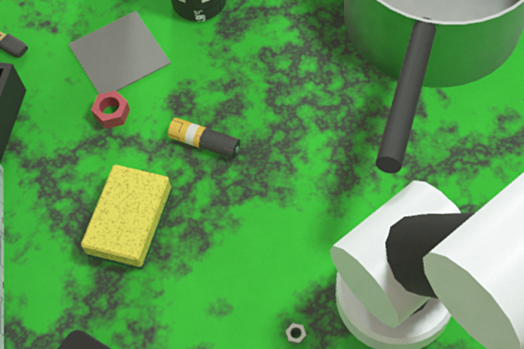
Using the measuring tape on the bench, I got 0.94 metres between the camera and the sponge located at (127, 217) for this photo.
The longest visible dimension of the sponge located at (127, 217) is 0.1 metres.
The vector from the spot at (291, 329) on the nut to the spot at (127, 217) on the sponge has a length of 0.21 metres.
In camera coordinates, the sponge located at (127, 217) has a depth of 0.94 metres.
